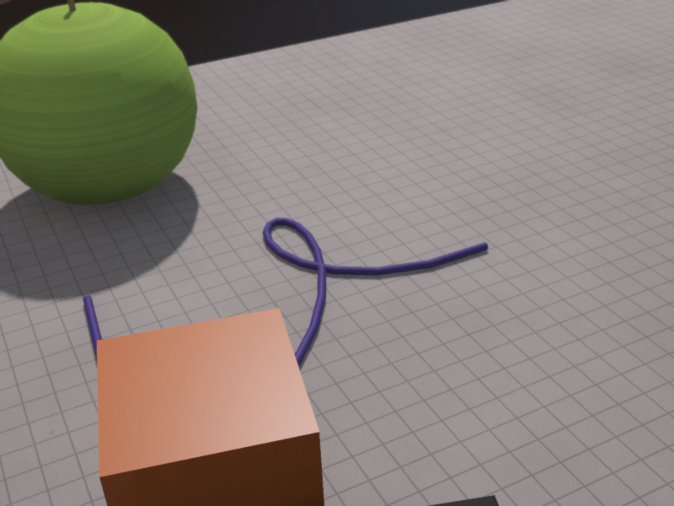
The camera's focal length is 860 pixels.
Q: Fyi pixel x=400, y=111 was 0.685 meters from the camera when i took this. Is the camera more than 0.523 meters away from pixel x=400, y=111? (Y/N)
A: Y.
